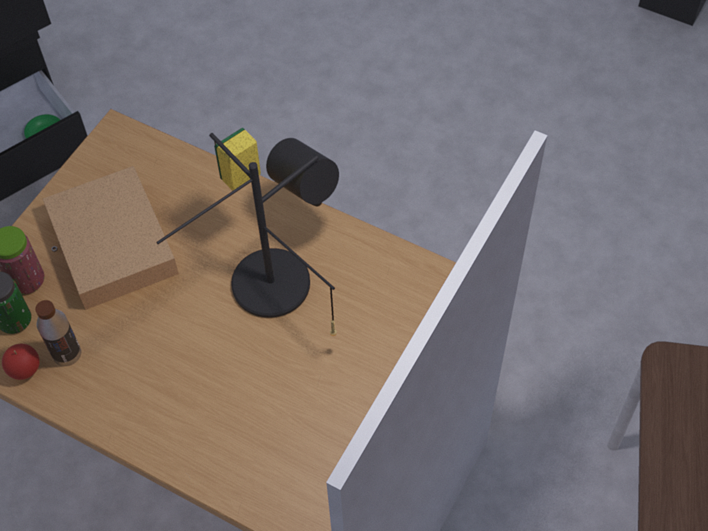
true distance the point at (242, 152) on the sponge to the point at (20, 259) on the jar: 0.4 metres
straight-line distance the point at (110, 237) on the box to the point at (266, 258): 0.3 metres
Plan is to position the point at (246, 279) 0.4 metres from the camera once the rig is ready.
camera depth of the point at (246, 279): 2.1 metres
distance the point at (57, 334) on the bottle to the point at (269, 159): 0.5 metres
